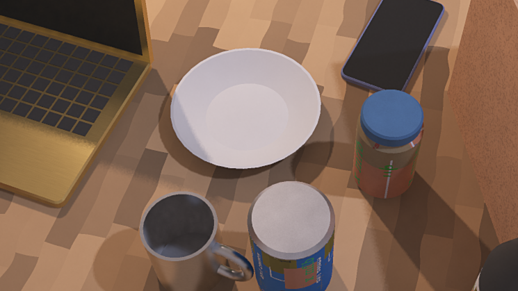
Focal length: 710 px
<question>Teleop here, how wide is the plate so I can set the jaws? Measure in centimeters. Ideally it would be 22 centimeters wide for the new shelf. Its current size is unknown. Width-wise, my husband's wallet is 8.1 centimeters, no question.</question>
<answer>about 16.2 centimeters</answer>
